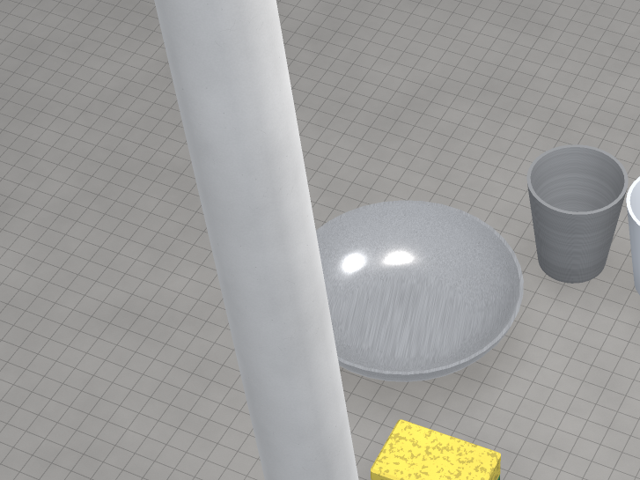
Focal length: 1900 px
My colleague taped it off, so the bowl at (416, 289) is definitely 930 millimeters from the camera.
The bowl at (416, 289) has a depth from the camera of 930 millimeters.
